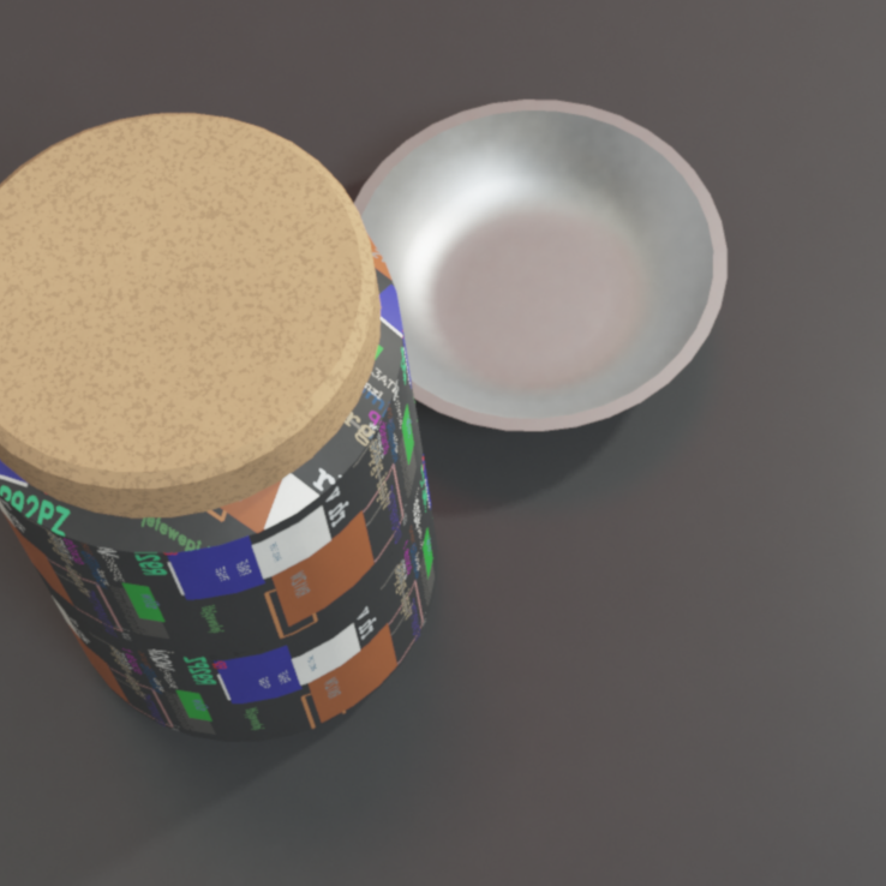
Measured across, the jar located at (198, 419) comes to 7.6 cm.
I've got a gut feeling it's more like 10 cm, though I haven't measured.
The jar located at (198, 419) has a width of 7.6 cm.
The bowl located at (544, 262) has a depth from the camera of 48.7 cm.
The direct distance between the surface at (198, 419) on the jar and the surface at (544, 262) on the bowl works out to 16.5 cm.
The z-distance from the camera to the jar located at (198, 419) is 33.6 cm.
